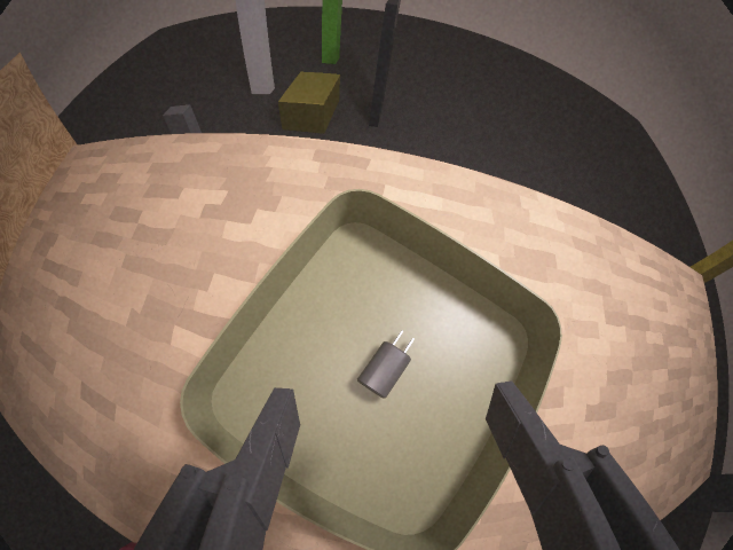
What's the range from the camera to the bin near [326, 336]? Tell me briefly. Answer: 261 mm, roughly.
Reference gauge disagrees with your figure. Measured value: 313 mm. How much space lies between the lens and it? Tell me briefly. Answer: The depth is 313 mm.
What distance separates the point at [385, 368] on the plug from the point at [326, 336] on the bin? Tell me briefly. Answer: It comes to 78 mm.
